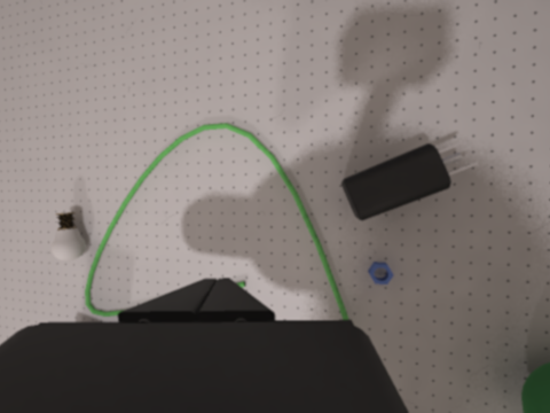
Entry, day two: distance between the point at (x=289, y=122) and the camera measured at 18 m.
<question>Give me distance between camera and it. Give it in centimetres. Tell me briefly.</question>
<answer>That 18 m doesn't fit this picture. I'd estimate 18.4 centimeters.</answer>
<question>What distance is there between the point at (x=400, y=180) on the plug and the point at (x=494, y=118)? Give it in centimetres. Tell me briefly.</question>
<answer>roughly 7.9 centimeters</answer>
